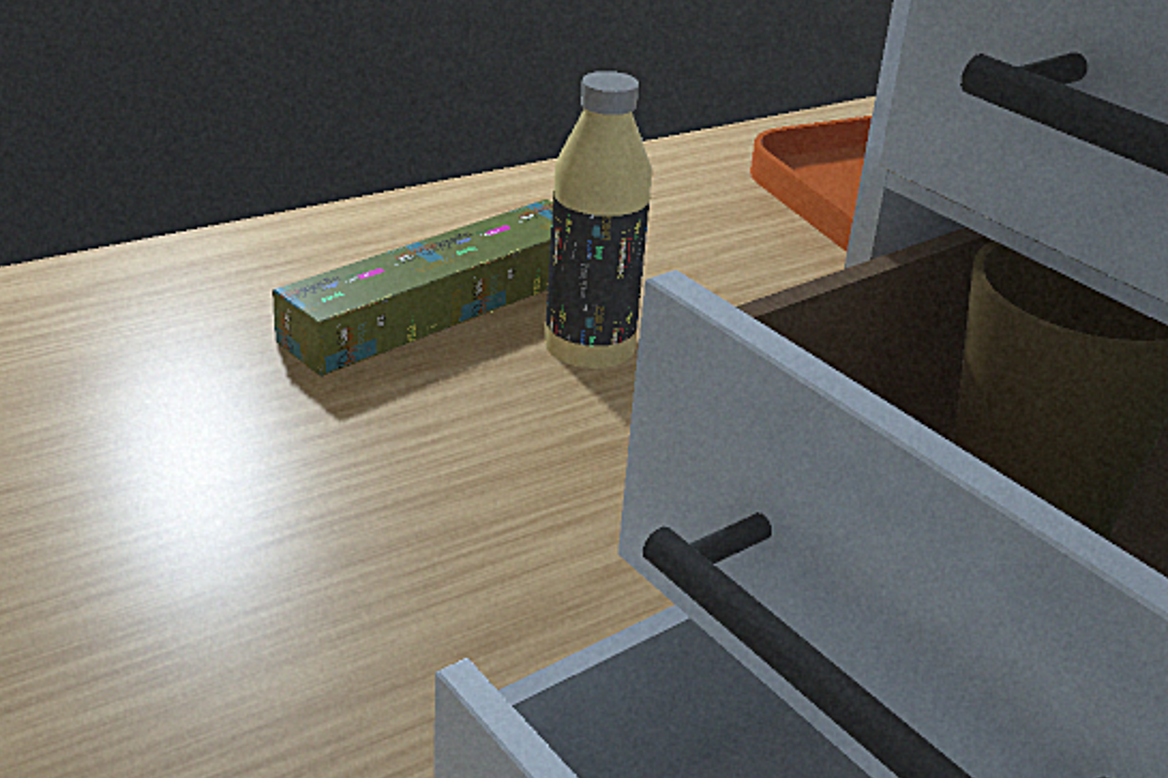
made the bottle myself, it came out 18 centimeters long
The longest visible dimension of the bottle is 18 centimeters.
